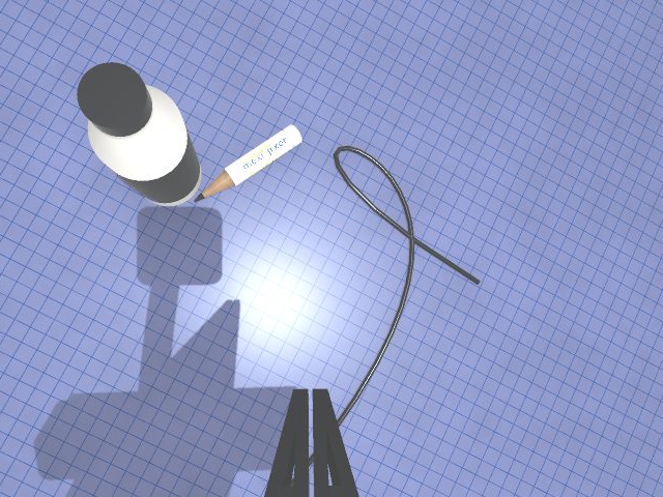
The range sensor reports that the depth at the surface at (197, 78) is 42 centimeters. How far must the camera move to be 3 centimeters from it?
39 centimeters.

